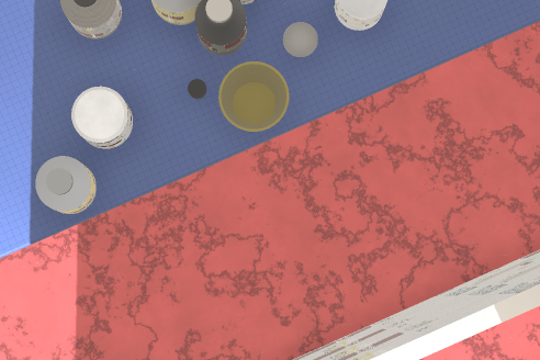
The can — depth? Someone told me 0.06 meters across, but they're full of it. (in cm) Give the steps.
Real size ≈ 7.6 cm
Edges: (80, 95), (125, 140)
Apparent size = √((125 - 80)² + (140 - 95)²) = 64 px
Focal length ≈ 2410 px
Depth = focal length · real size / apparent size = 2410 · 7.6 / 64 = 286.2 cm
